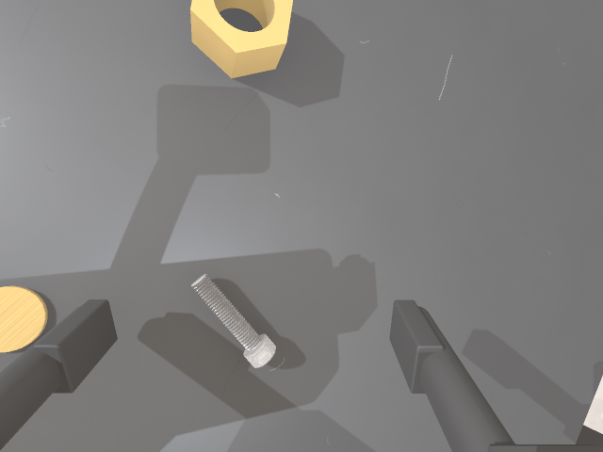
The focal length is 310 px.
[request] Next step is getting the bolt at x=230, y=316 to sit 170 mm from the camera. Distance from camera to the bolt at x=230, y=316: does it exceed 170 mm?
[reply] No
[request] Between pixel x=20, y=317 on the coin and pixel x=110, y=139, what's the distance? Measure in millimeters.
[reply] Around 74 mm
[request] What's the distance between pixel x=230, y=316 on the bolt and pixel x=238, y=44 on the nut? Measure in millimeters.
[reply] Around 110 mm
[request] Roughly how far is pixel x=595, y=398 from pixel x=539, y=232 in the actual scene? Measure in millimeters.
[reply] Around 2051 mm
